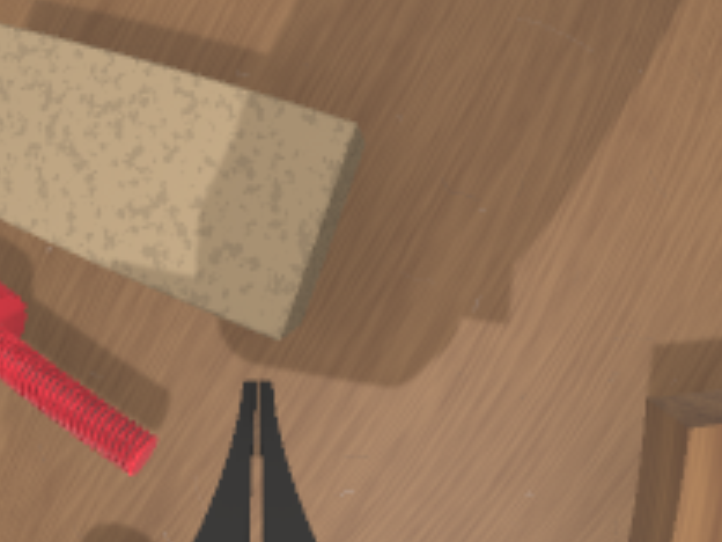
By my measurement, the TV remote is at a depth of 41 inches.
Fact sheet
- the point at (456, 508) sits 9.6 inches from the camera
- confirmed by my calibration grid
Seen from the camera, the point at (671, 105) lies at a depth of 9 inches.
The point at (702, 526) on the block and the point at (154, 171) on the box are 9.7 inches apart.
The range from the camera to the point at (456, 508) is 9.6 inches.
